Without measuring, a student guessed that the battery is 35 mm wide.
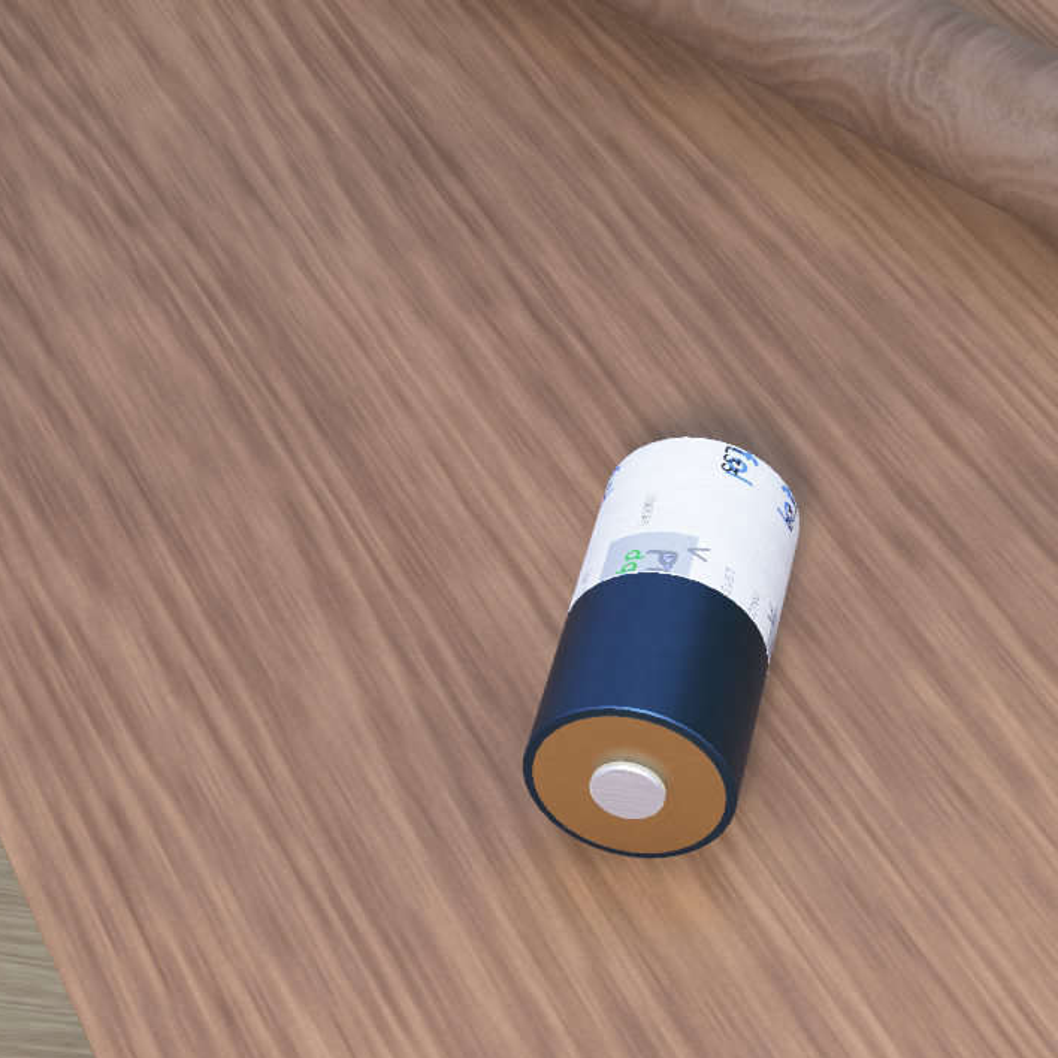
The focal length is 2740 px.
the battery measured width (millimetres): 25
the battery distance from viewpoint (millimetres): 323
